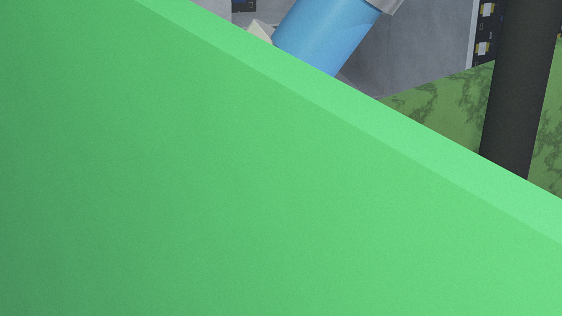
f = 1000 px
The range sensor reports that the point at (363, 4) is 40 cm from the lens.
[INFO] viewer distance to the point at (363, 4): 40 cm.
